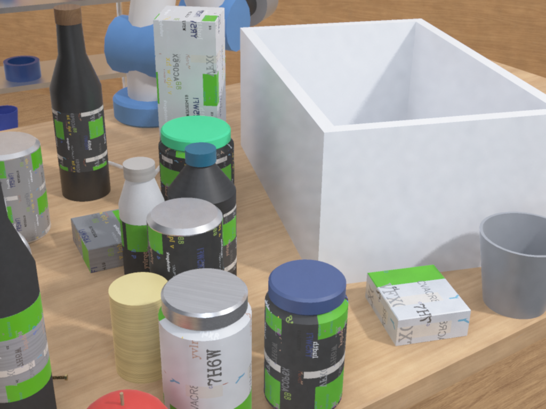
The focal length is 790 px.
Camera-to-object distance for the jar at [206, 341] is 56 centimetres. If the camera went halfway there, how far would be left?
28 centimetres
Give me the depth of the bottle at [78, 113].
92.4 centimetres
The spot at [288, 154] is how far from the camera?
87.3 centimetres
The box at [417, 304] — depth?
73.4 centimetres
